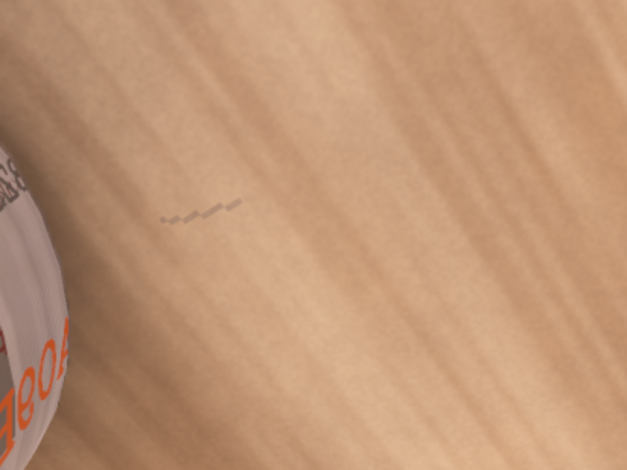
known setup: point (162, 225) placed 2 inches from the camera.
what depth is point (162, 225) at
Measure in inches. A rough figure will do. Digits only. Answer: 2
